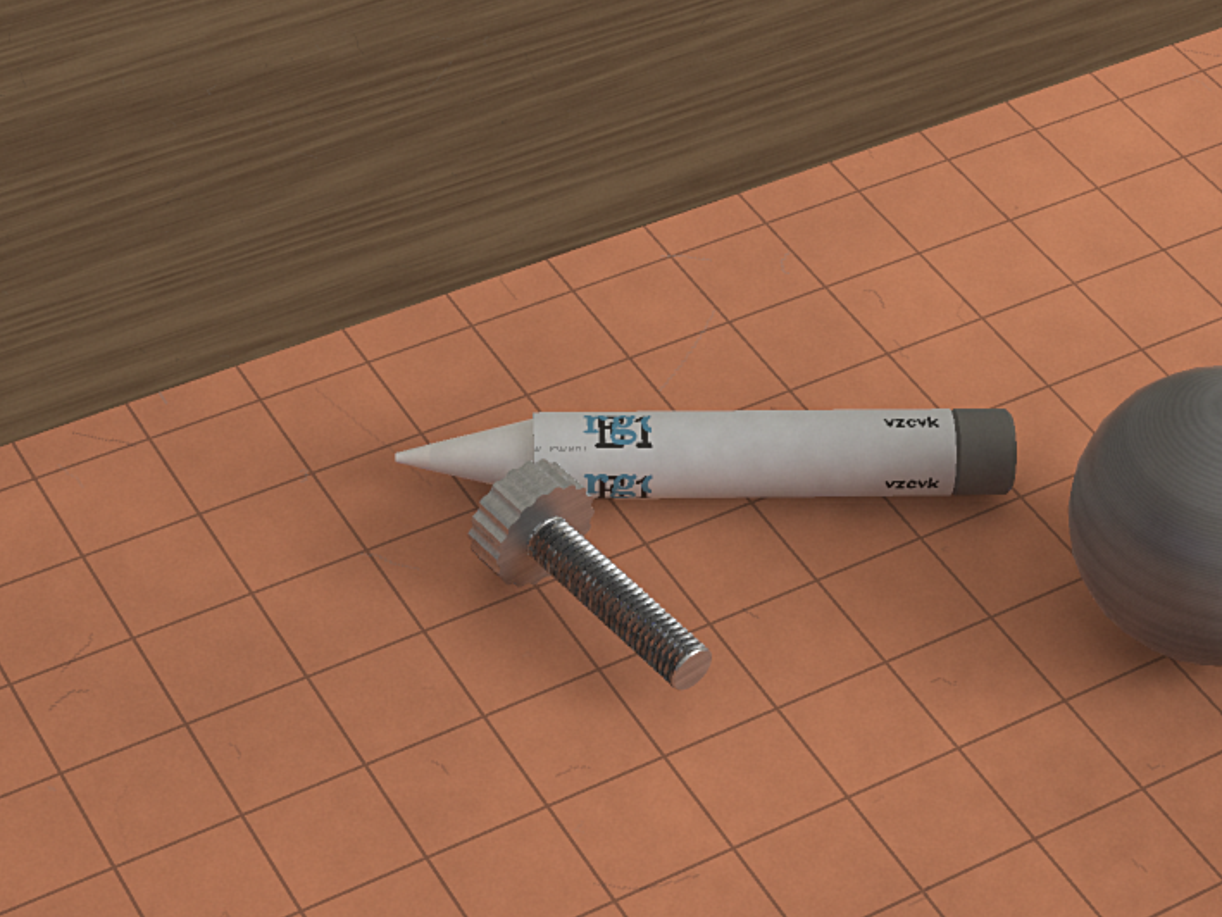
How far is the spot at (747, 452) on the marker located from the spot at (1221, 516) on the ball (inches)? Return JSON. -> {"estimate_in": 4}
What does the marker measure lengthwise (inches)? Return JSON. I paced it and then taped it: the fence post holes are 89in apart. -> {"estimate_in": 4.9}
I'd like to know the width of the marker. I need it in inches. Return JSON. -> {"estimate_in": 0.7}
